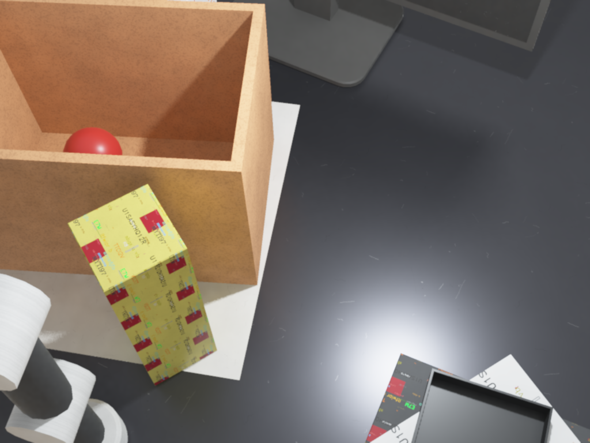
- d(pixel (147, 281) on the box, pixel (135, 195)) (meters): 0.07
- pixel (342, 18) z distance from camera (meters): 1.02
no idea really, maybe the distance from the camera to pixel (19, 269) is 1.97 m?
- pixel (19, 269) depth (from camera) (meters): 0.84
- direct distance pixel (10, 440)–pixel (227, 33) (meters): 0.46
